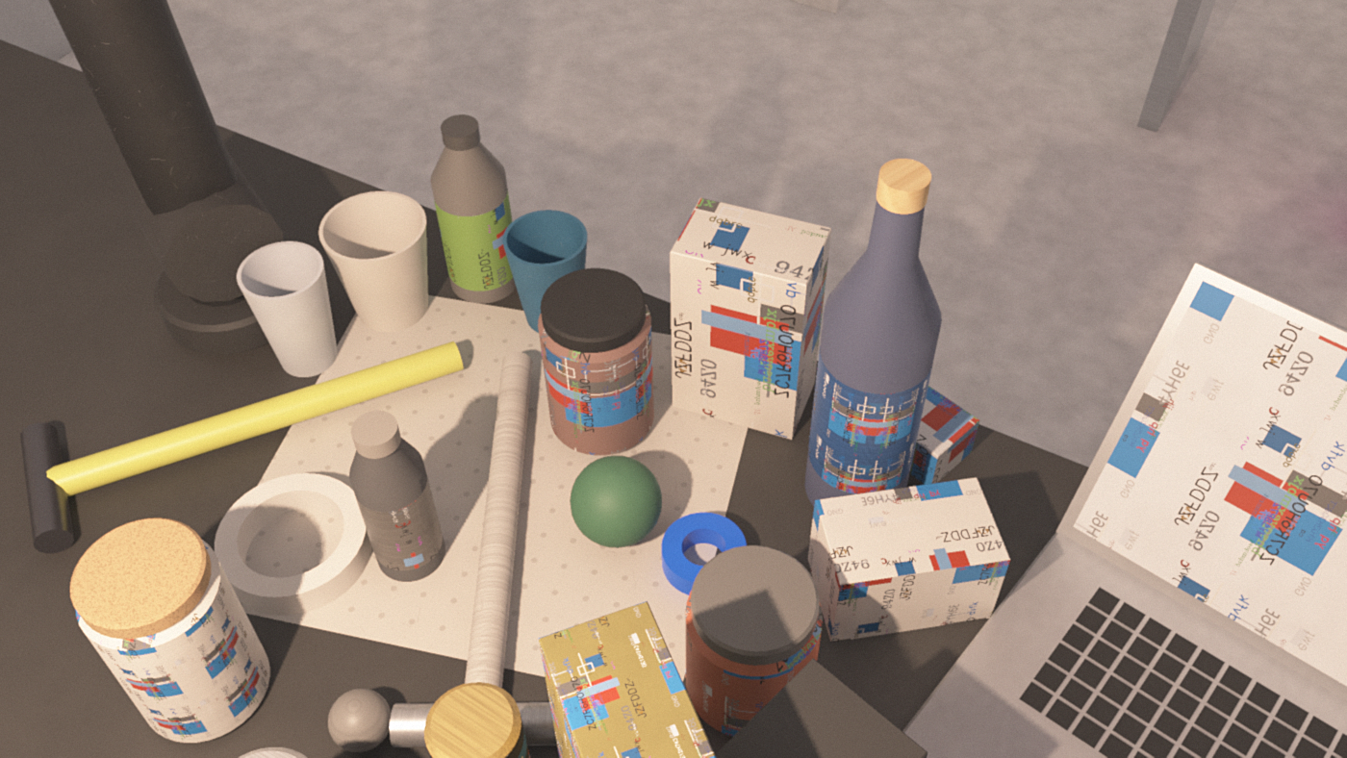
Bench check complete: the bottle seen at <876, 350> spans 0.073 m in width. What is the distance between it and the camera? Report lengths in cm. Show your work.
Physical span ≈ 7.3 cm (your figure)
Edges: (823, 327), (937, 341)
Apparent span = √((937 − 823)² + (341 − 327)²) = 115 px
Focal length ≈ 1250 px
Distance = focal length × physical span ÷ apparent span = 1250 × 7.3 ÷ 115 = 79.3 cm
